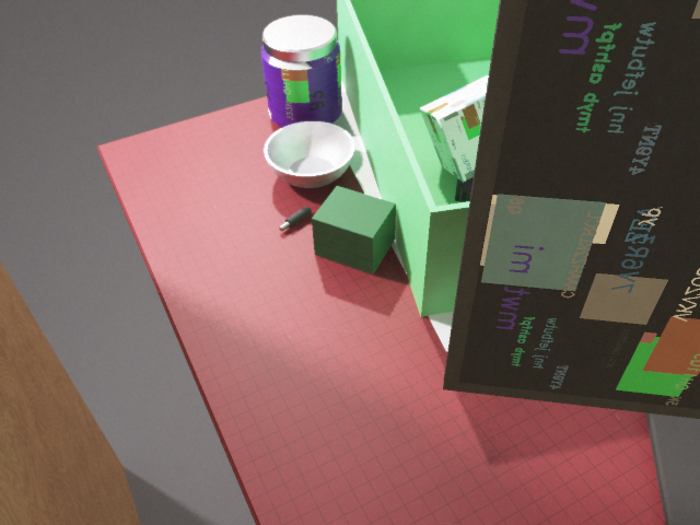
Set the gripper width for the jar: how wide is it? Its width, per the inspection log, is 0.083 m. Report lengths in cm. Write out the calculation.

True size ≈ 8.3 cm (as stated)
There's nothing to calculate: the width is 8.3 cm.
